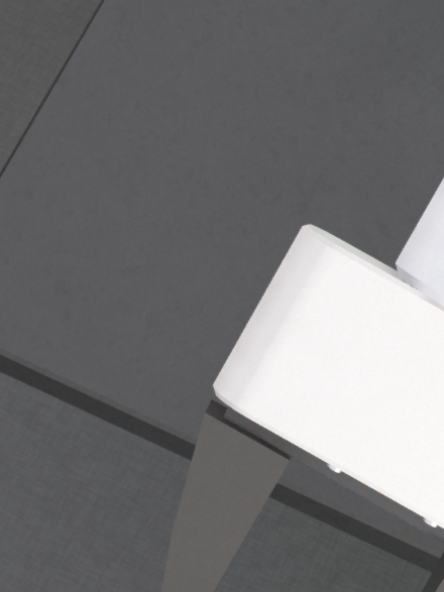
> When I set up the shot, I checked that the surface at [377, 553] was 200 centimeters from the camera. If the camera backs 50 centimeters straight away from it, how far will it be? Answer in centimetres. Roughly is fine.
250 centimeters
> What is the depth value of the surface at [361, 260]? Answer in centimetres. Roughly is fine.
roughly 71 centimeters
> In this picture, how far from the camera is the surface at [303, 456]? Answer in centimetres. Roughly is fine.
roughly 74 centimeters
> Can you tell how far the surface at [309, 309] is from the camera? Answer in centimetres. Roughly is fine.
roughly 72 centimeters
